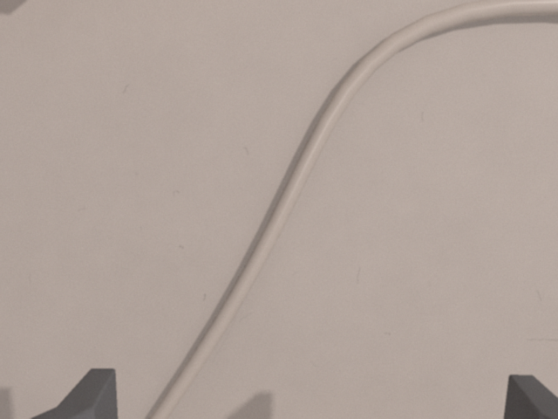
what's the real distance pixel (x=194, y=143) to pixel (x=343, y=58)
Approximately 59 mm.
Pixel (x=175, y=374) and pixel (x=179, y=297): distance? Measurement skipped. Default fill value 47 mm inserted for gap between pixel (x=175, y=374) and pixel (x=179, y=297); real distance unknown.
Approximately 33 mm.
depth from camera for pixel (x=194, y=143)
Approximately 191 mm.
